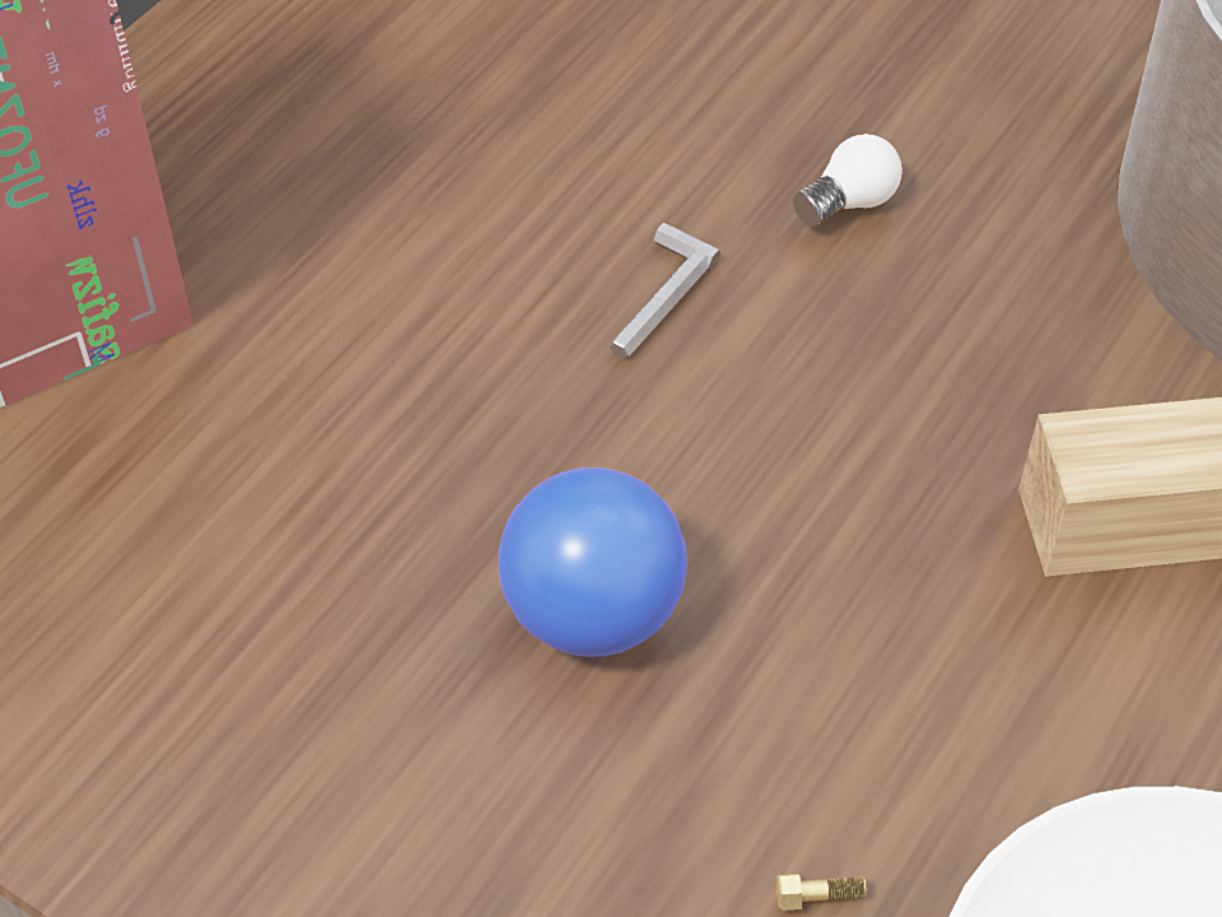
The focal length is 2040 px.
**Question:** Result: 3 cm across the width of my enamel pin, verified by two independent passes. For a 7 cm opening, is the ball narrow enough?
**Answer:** yes

